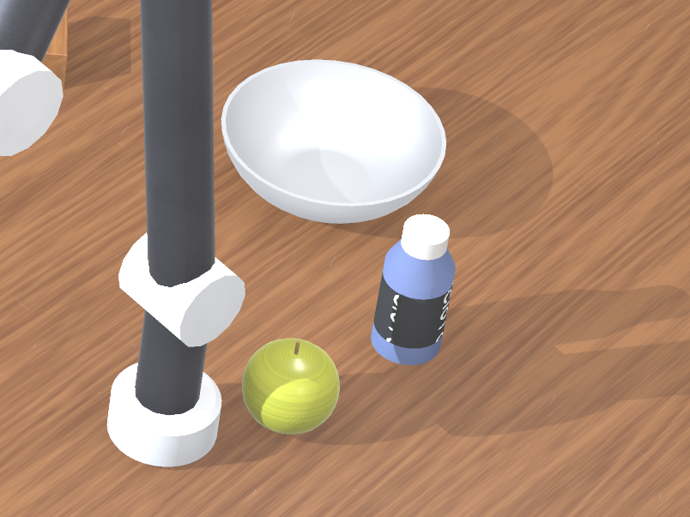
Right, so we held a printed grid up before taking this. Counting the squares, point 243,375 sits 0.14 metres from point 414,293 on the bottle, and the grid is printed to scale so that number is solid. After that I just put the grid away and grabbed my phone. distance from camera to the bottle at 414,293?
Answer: Approx. 2.88 metres.
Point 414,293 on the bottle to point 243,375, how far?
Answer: 0.14 metres.
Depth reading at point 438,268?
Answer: Approx. 2.88 metres.
